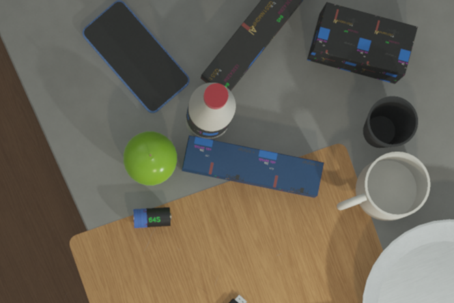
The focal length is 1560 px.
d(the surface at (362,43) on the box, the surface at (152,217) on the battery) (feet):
1.2
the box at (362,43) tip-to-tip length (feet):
0.4
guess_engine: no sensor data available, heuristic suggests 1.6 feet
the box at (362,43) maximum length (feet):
0.4
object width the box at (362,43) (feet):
0.3
